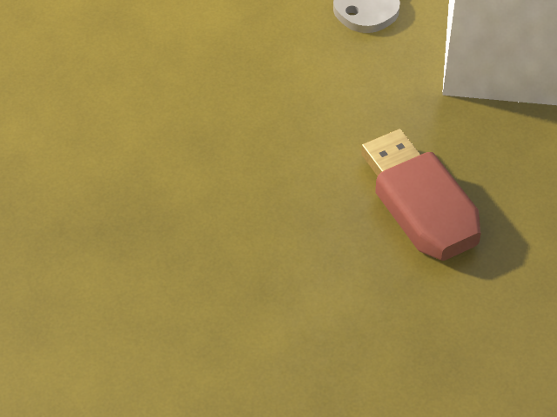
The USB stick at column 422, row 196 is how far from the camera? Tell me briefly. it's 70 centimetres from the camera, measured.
It's 70 centimetres away.
